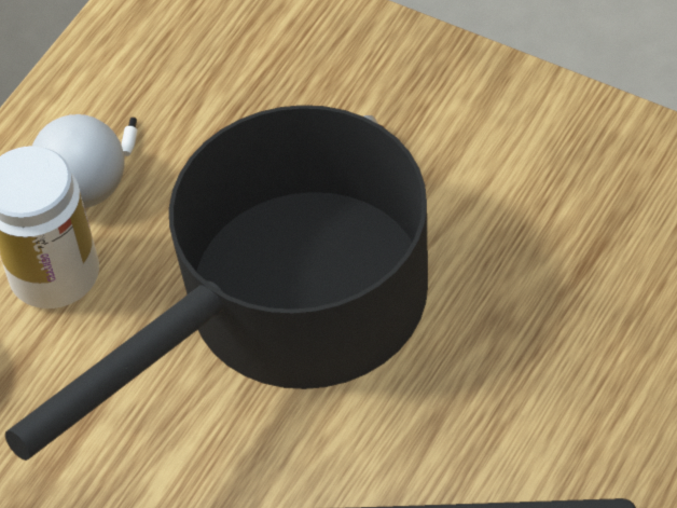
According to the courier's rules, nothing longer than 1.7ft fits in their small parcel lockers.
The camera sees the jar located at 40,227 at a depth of 4.8ft.
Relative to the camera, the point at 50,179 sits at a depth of 4.8ft.
